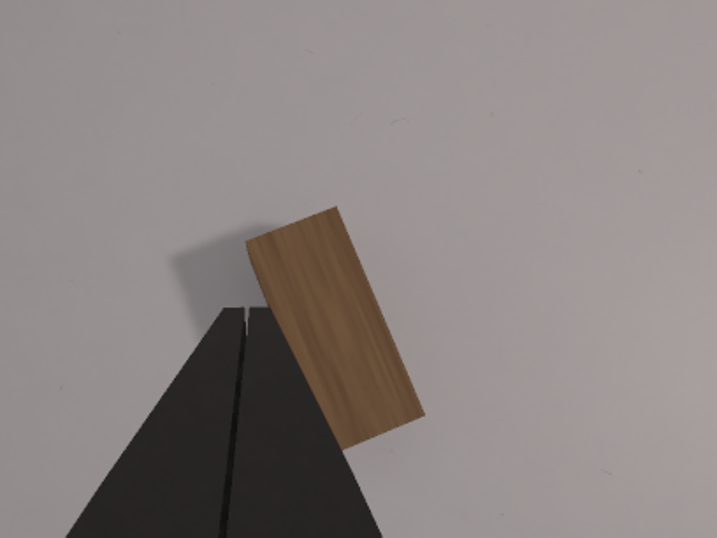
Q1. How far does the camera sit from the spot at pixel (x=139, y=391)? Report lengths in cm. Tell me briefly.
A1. Estimated at 30.8 cm.

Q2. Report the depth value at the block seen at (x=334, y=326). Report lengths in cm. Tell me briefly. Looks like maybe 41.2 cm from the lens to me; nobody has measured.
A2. Roughly 28.4 cm from the viewpoint.

